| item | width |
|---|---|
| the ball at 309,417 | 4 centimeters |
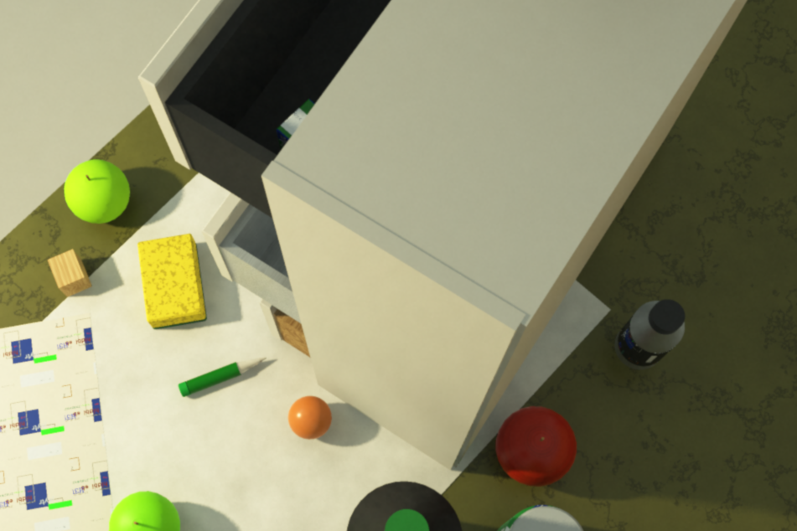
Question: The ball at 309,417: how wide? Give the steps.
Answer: True size ≈ 4.0 cm, as given
No estimate is needed, so the answer is 4.0 cm.
